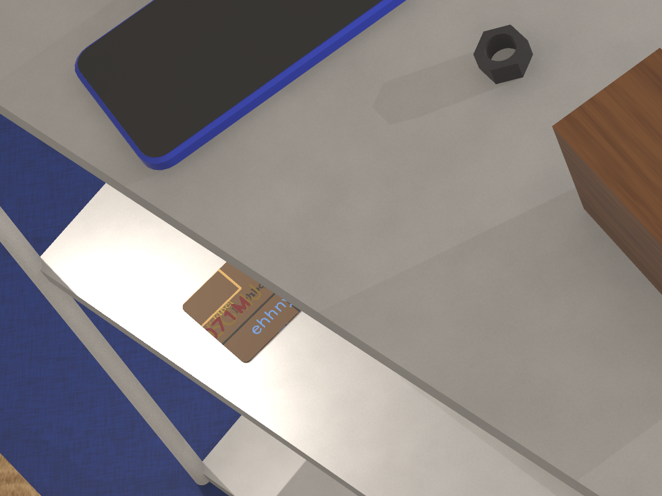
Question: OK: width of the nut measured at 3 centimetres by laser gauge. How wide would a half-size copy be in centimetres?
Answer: 1.5

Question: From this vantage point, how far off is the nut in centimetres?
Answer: 131.6

